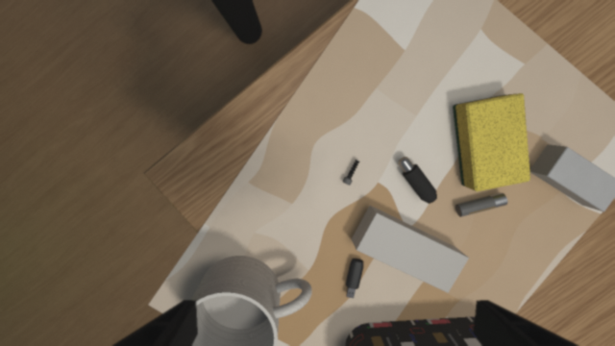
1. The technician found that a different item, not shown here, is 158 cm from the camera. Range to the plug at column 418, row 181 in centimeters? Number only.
34
